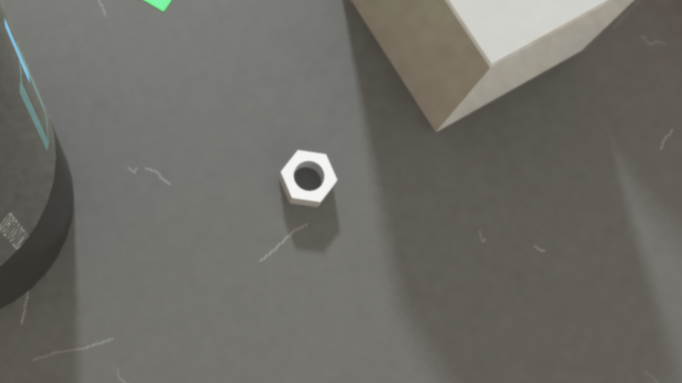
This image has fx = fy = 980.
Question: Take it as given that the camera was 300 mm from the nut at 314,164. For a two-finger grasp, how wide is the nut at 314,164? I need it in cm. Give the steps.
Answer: Distance from the camera = 30.0 cm (as stated)
Edge pixels: (287, 163), (326, 193)
Span in pixels = sqrt((326 - 287)^2 + (193 - 163)^2) = 49 px
Real span = distance from the camera * span in pixels / focal length = 30.0 * 49 / 980 = 1.5 cm
